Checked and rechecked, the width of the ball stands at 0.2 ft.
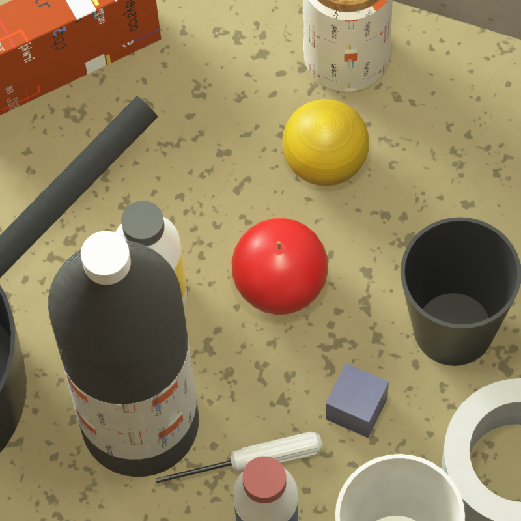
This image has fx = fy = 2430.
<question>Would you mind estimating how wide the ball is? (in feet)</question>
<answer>It's 0.2 ft, as stated.</answer>
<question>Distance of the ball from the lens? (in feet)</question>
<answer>That's 5.6 ft.</answer>
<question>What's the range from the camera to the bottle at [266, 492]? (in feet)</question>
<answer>5.1 ft.</answer>
